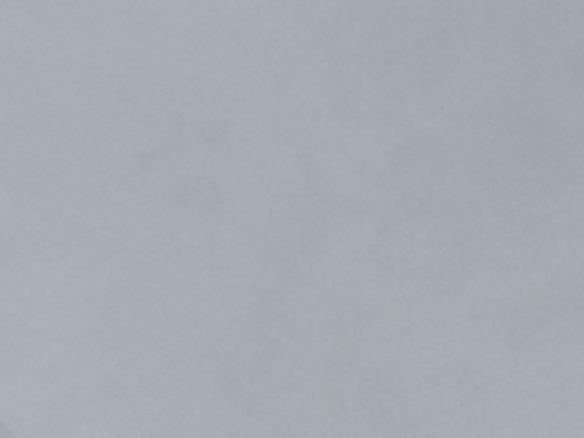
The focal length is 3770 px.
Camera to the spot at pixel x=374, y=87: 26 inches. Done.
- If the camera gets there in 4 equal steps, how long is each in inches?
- 6.5 inches
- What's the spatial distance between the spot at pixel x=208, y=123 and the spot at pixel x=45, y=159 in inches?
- Approximately 1.1 inches
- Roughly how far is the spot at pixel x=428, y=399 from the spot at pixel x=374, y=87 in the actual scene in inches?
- Approximately 2.2 inches
